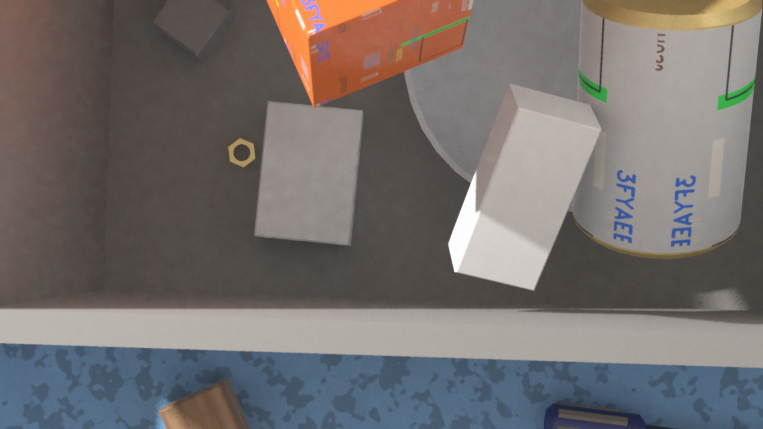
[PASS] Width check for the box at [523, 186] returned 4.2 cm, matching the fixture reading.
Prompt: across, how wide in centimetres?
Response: 4.2 cm

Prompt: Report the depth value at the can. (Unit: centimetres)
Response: Around 58.6 cm

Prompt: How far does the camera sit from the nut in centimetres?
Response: Around 72.4 cm

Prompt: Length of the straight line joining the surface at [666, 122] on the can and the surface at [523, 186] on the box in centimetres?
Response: Around 6.4 cm

